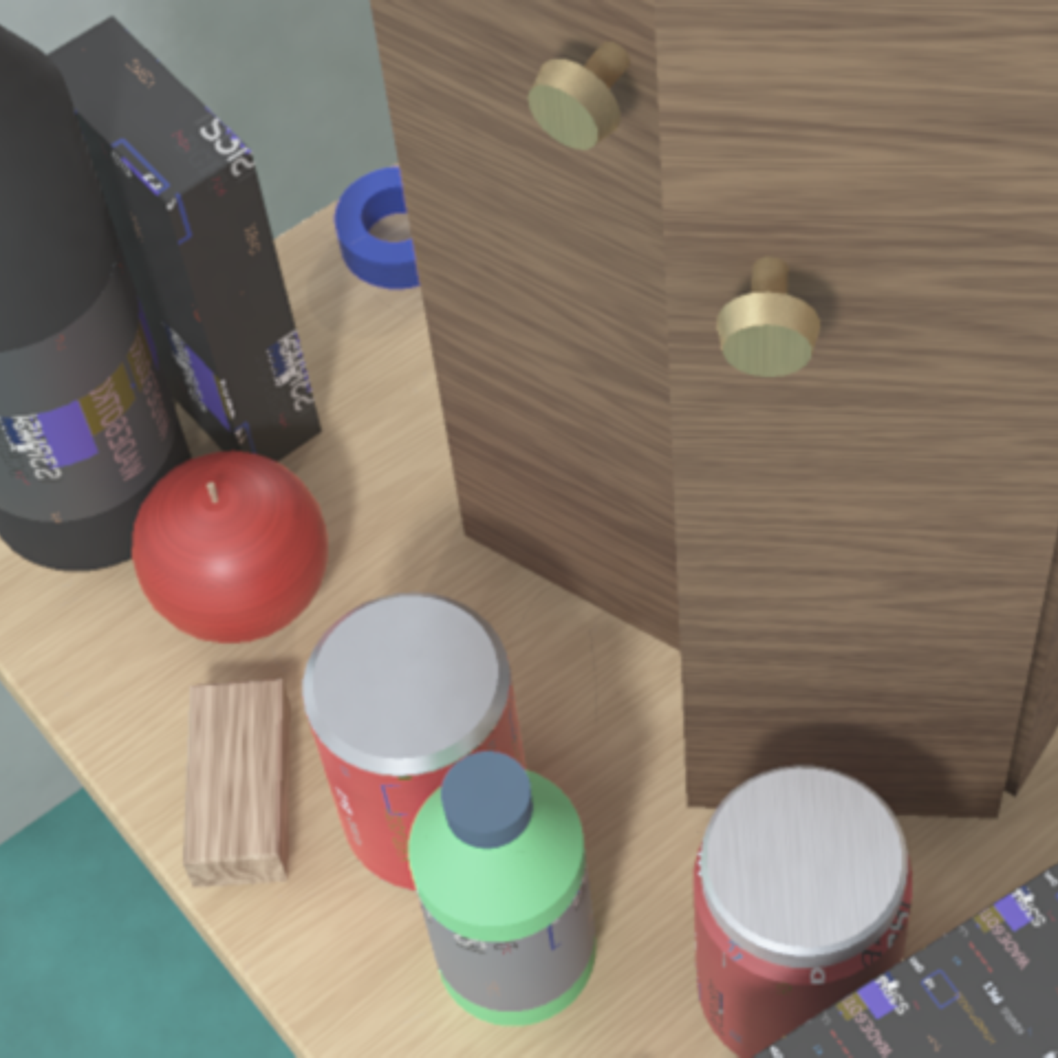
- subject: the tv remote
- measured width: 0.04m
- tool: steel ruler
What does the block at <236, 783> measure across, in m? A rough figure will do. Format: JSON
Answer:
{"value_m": 0.04}
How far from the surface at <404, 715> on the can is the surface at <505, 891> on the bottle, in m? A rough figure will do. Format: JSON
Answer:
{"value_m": 0.08}
